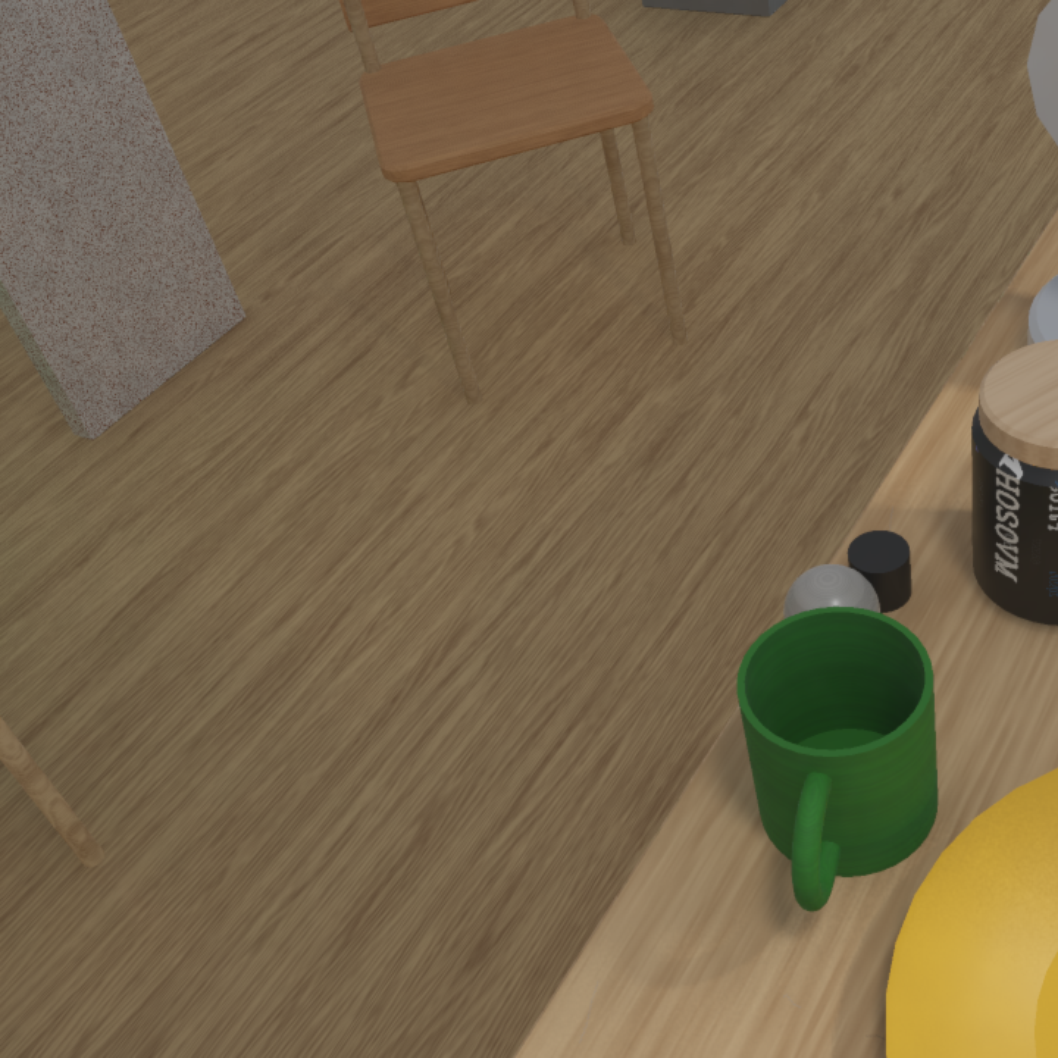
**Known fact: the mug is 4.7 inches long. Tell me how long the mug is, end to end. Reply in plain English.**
The longest visible dimension of the mug is 4.7 inches.

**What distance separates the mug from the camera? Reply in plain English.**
The camera is separated from the mug by 25.7 inches.

